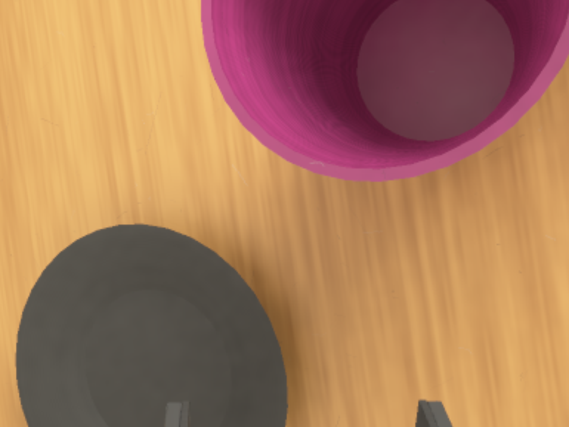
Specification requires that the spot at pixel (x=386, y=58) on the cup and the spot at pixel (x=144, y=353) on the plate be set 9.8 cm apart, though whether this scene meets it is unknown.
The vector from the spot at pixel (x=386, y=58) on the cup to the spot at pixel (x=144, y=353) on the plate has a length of 16.8 cm.
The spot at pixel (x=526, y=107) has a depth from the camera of 15 cm.
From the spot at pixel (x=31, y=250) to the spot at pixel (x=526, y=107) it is 25.9 cm.
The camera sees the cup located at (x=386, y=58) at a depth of 26.5 cm.
